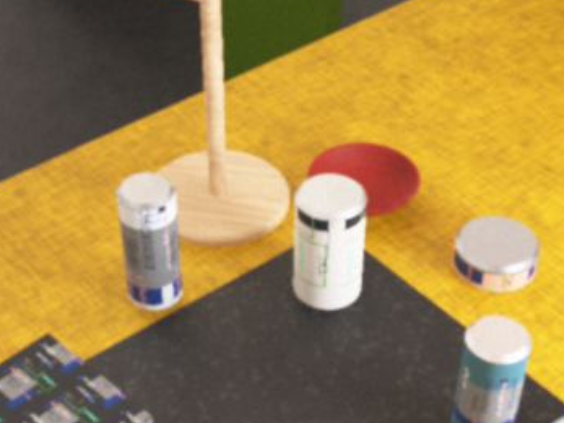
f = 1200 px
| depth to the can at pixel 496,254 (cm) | 118 |
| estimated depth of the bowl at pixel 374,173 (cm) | 133 |
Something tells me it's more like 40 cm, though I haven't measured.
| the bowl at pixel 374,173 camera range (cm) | 133 |
